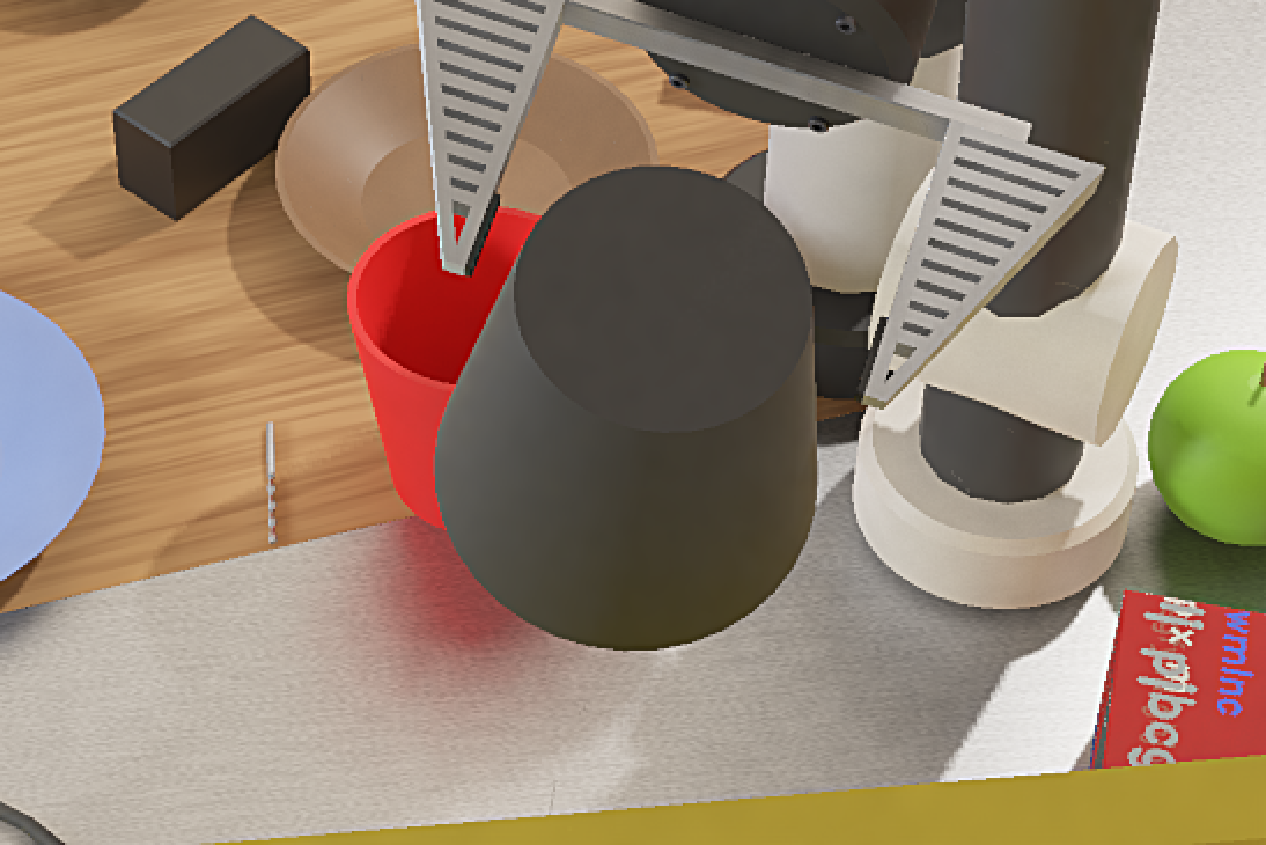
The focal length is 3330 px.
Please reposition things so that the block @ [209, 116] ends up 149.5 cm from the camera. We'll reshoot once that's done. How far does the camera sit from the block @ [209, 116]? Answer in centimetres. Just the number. 123.4
